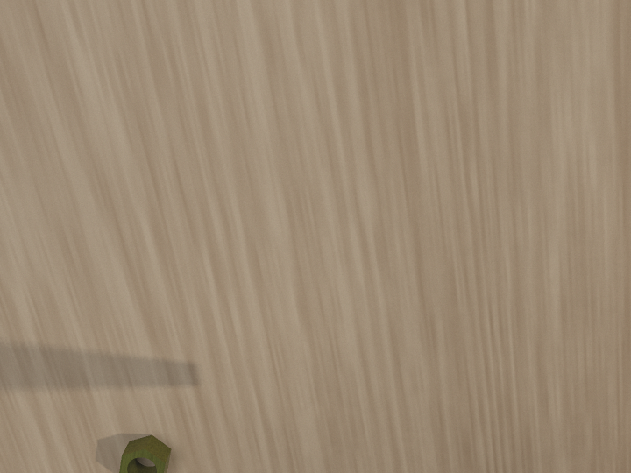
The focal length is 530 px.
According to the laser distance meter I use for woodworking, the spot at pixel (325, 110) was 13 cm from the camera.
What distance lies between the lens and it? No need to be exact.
13 cm
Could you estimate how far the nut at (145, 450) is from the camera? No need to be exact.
15 cm
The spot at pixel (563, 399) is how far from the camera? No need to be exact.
15 cm
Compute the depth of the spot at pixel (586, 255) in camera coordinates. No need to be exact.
14 cm
